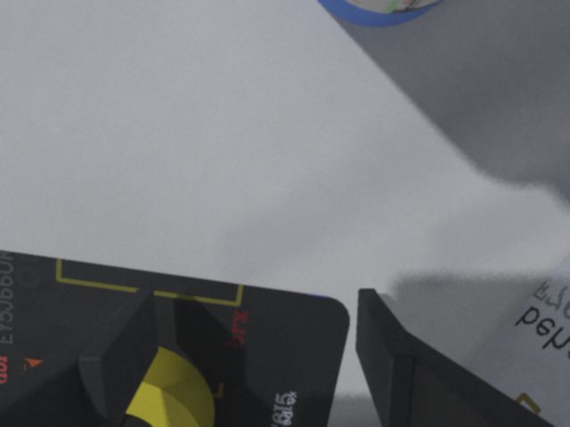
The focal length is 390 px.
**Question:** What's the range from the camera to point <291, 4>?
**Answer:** It's about 11.3 cm away.

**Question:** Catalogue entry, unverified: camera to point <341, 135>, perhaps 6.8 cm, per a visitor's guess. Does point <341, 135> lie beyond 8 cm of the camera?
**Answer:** Yes.

